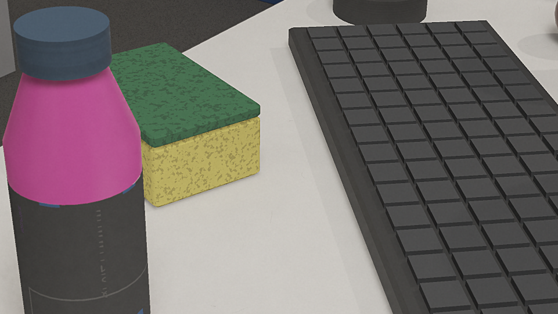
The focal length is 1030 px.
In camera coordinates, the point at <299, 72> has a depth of 0.61 m.
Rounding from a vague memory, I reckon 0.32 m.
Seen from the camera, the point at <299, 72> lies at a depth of 0.61 m.
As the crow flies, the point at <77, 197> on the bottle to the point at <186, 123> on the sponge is 0.14 m.
